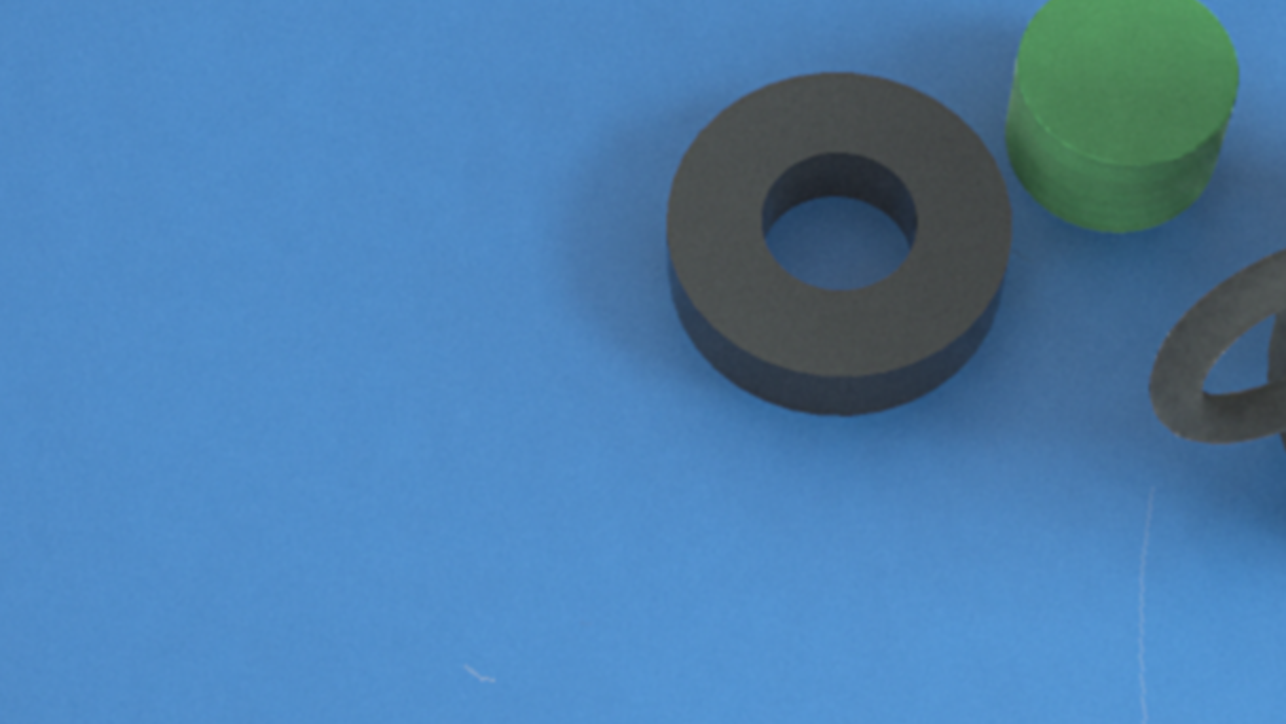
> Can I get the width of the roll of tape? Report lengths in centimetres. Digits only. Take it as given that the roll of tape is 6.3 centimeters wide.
6.3
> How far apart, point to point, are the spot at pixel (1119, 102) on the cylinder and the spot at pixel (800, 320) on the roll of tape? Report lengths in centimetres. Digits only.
7.2
